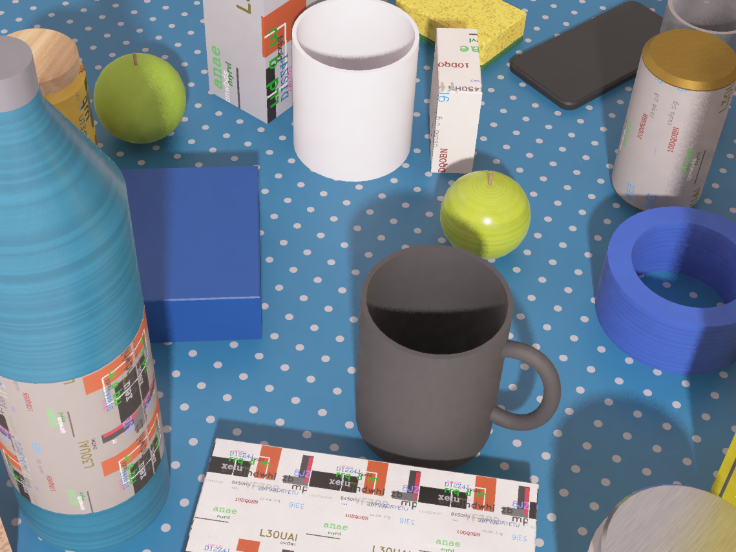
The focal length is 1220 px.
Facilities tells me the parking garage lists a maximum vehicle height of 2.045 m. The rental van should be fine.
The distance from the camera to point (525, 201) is 0.825 m.
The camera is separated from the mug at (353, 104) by 0.847 m.
